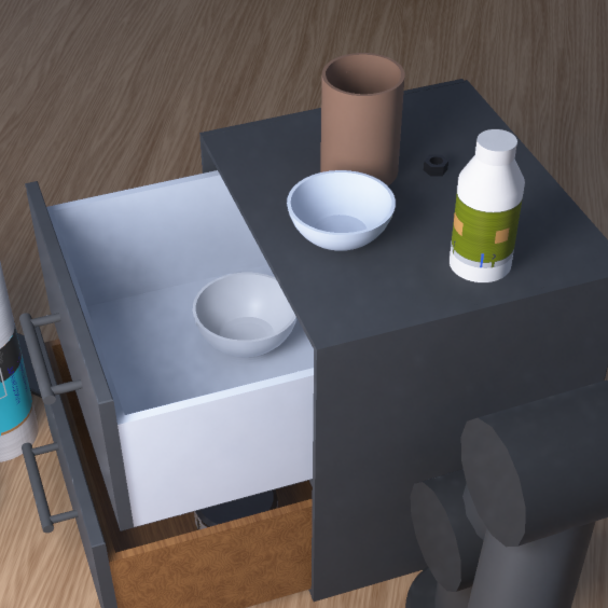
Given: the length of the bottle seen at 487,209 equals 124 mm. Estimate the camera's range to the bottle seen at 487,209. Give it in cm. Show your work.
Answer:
Physical size = 12.4 cm (given)
Opposite edges: (476, 280), (499, 129)
Size in the image = sqrt((499 - 476)**2 + (280 - 129)**2) = 153 px
Focal length ~ 1190 px
Depth = focal length * physical size / size in the image = 1190 * 12.4 / 153 = 96.4 cm
